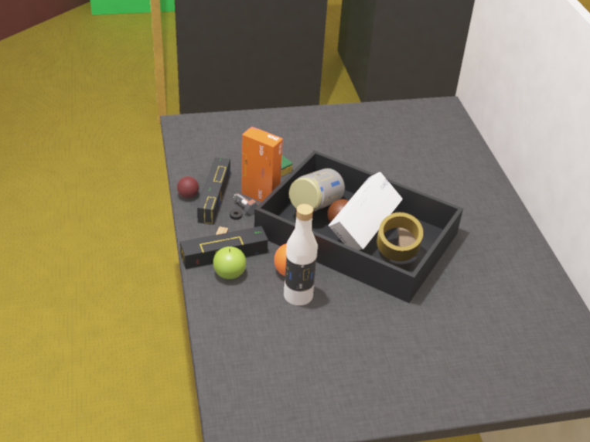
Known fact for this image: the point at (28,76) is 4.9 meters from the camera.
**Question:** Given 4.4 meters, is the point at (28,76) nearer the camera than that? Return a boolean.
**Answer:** False

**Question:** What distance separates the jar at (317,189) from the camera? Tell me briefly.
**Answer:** Depth: 2.4 meters.

